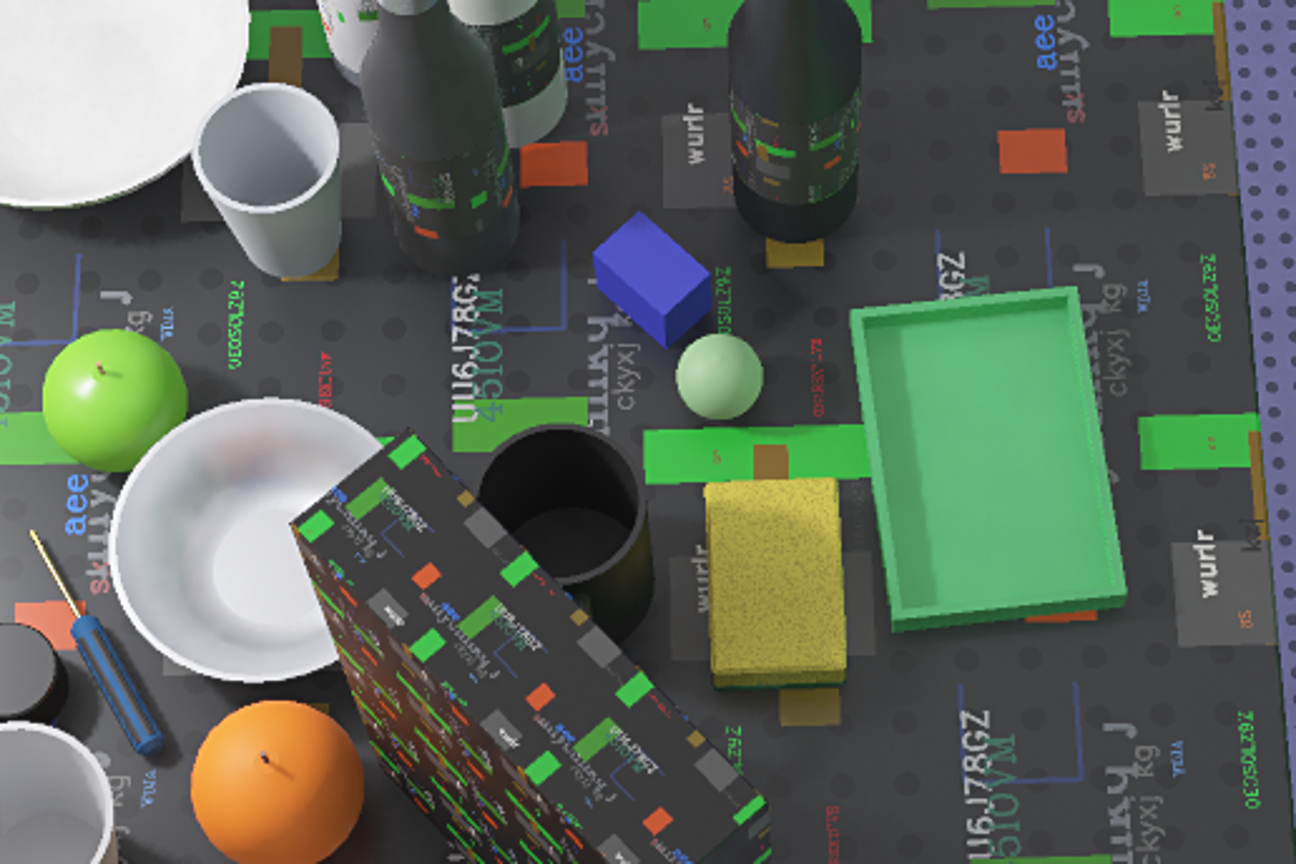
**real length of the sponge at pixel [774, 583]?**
About 0.1m.

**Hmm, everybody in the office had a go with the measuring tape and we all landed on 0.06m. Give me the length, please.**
0.06m.

